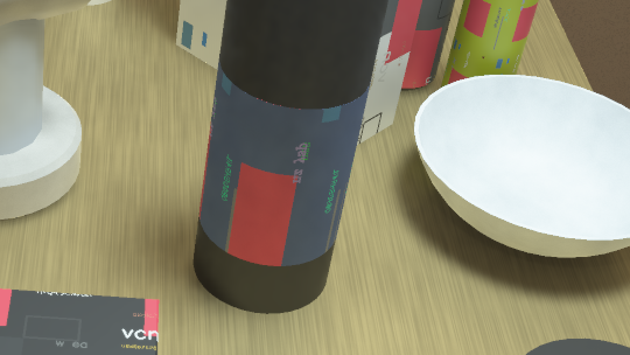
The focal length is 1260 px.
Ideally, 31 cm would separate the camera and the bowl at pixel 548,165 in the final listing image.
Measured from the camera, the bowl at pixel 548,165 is 94.7 cm away.
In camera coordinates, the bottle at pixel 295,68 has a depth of 67.4 cm.
